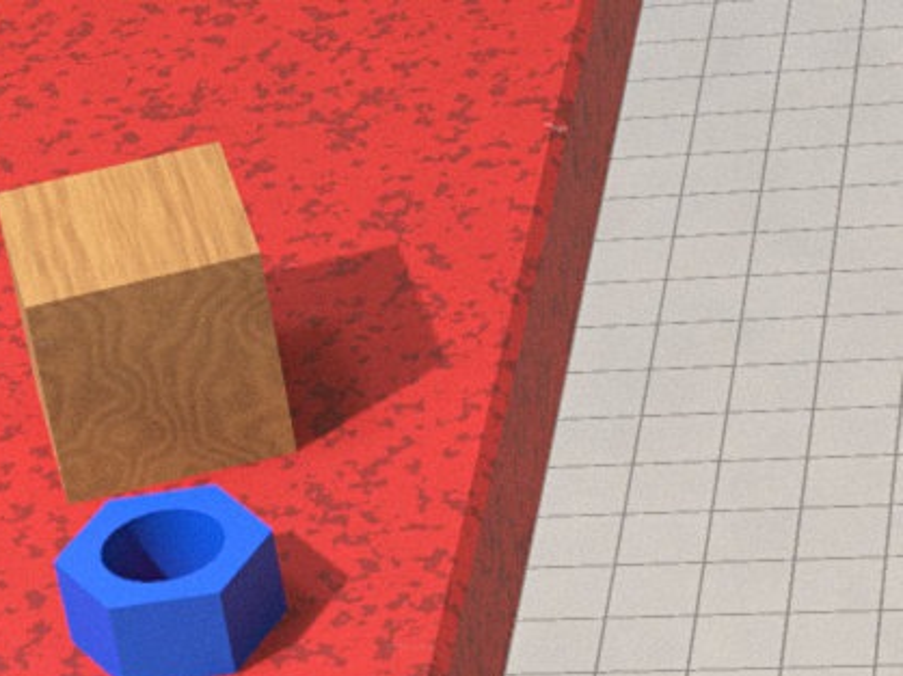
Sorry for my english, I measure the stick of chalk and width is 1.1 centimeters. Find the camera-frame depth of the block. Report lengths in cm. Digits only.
63
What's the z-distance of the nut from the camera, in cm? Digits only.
60
